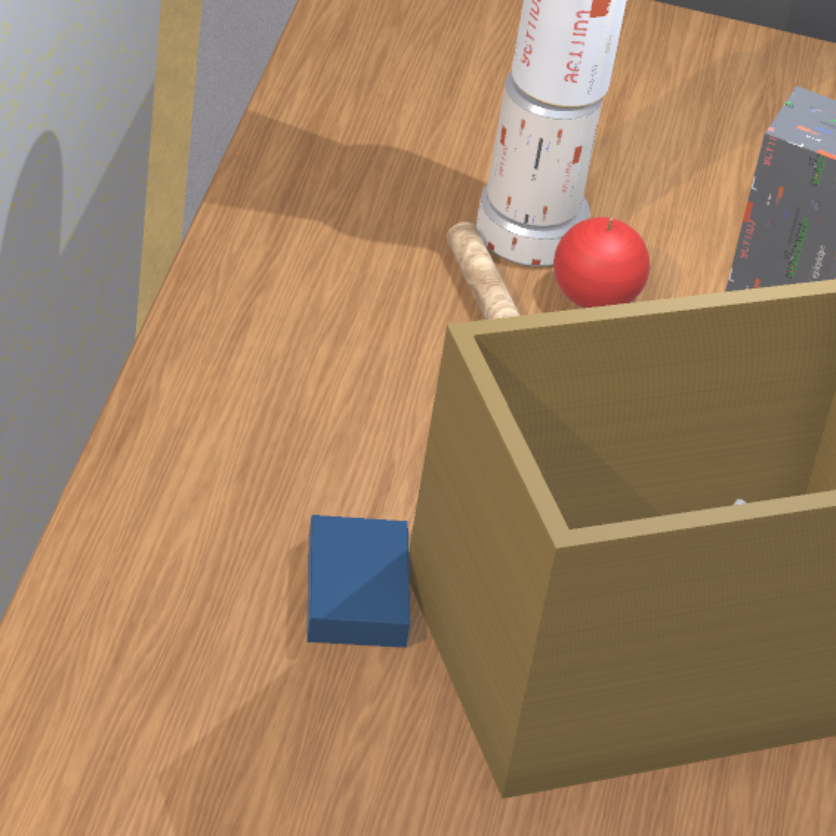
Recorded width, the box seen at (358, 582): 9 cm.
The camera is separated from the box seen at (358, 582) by 247 cm.
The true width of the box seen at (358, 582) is 9 cm.
